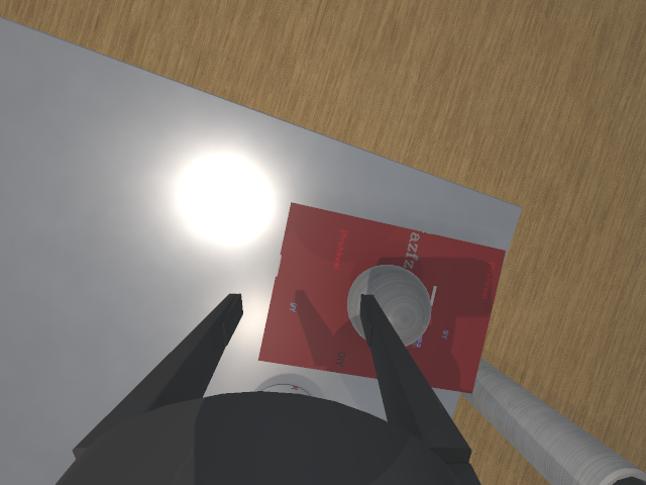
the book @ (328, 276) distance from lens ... 23.3 centimeters
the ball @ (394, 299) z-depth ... 17.4 centimeters
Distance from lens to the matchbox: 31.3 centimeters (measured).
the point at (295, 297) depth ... 23.1 centimeters
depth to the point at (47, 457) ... 24.7 centimeters
